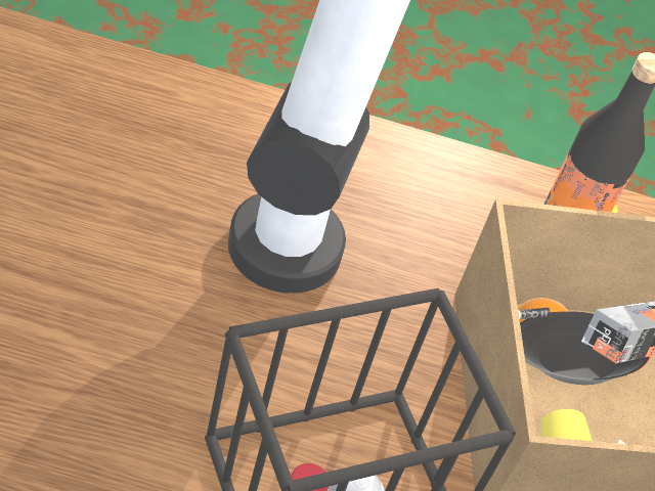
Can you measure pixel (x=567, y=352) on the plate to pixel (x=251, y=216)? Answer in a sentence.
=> Going straight from pixel (x=567, y=352) on the plate to pixel (x=251, y=216) covers 39 centimeters.
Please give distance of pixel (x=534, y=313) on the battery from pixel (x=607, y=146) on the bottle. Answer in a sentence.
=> The 3D distance between pixel (x=534, y=313) on the battery and pixel (x=607, y=146) on the bottle comes to 20.4 centimeters.
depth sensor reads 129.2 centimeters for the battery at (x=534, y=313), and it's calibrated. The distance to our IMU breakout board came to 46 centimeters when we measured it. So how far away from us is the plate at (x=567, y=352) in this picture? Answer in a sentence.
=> Relative to the camera, the plate at (x=567, y=352) sits at a depth of 127.1 centimeters.
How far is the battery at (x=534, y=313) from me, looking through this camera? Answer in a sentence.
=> The z-distance from the camera to the battery at (x=534, y=313) is 129.2 centimeters.
